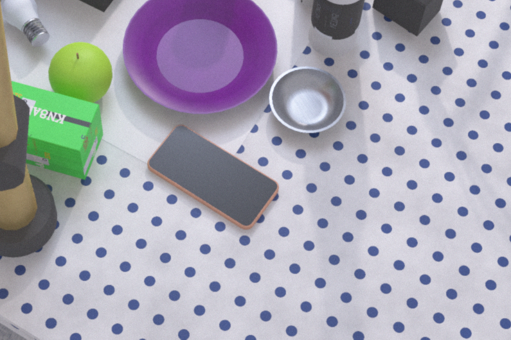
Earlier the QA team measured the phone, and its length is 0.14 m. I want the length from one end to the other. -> 0.14 m
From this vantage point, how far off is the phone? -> Around 1.33 m
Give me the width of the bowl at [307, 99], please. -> Around 0.09 m
